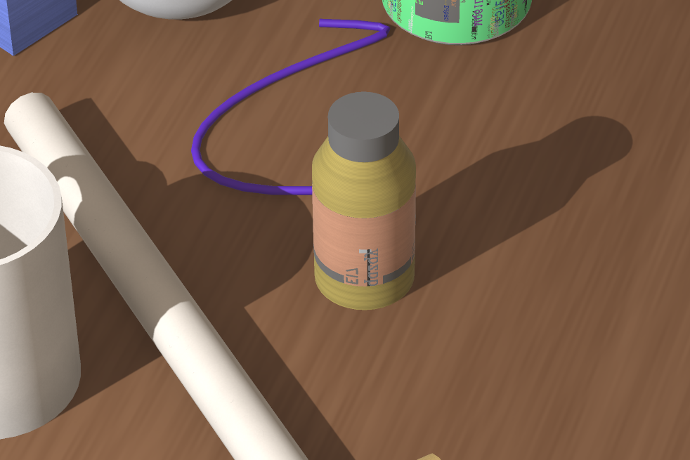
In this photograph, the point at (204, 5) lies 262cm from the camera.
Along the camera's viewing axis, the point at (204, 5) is 262cm out.
